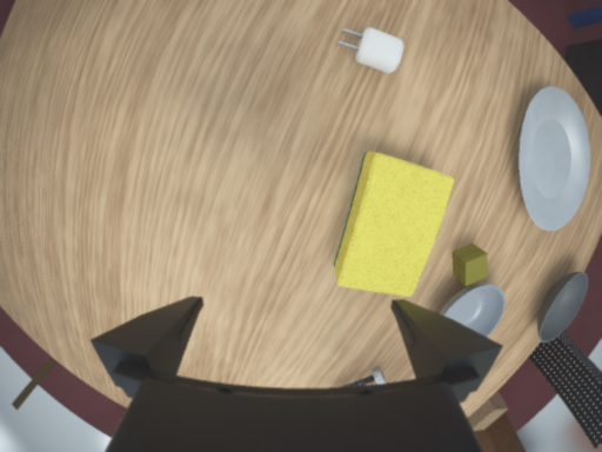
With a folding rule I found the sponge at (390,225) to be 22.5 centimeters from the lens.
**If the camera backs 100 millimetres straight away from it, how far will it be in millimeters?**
325

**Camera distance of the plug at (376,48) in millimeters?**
185

